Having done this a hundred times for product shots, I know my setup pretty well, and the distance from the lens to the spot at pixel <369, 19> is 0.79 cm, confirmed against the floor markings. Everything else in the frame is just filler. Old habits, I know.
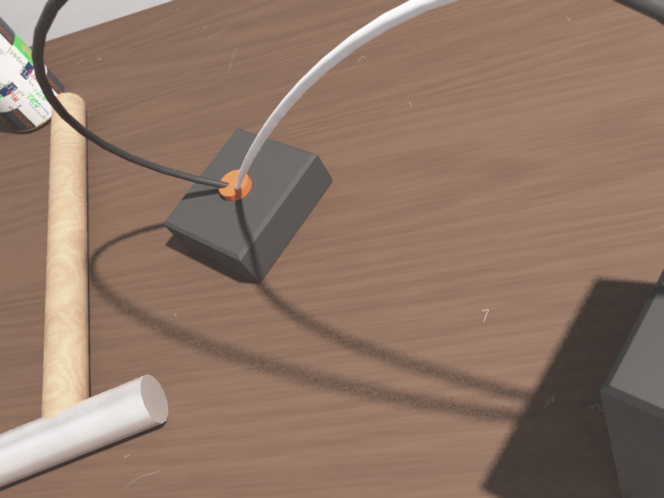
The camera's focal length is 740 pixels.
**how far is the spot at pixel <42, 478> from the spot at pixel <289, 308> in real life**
16.4 cm

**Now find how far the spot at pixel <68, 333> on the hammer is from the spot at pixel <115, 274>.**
5.7 cm

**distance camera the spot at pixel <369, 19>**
0.79 cm can't be right. It looks like about 51.1 cm.

